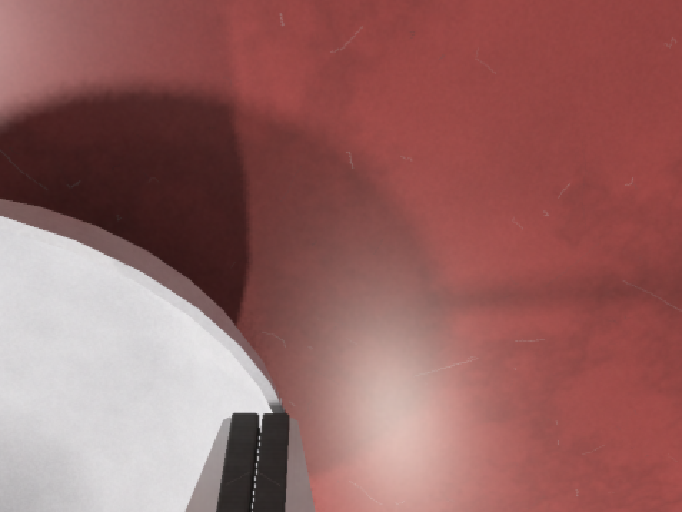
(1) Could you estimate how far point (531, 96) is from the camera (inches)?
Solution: 5.2 inches.
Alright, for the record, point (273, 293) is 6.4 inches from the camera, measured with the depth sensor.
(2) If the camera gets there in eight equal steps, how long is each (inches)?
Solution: It works out to 0.8 inches.
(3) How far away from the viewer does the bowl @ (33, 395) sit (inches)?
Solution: The camera is 7.1 inches from the bowl @ (33, 395).
